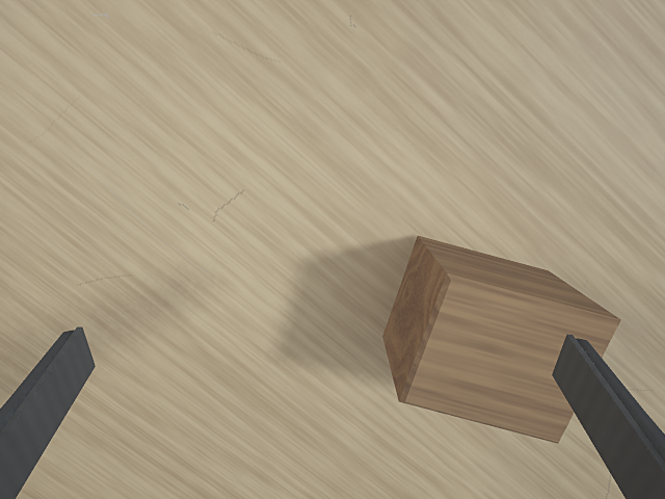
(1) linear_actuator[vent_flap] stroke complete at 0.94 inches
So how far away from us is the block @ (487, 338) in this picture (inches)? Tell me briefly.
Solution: It's roughly 5.1 inches from the lens.
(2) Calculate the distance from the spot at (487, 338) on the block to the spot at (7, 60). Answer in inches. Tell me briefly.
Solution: Around 7.3 inches.
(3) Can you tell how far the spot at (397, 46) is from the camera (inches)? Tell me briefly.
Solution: The depth is 6 inches.
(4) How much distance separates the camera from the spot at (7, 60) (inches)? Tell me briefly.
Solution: That's 5.9 inches.
